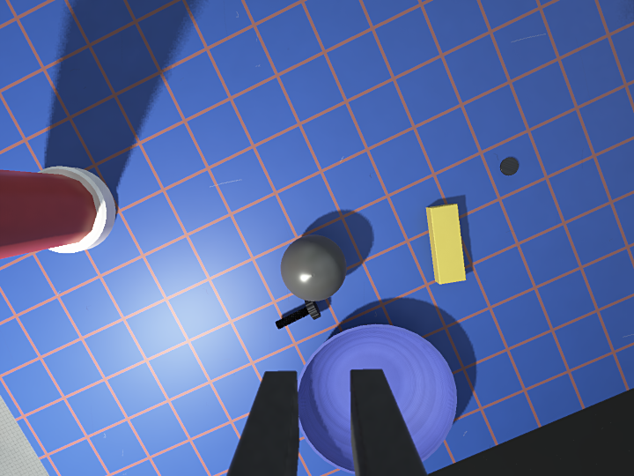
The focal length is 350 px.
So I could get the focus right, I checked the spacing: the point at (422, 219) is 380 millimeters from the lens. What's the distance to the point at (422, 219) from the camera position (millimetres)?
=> 380 millimeters
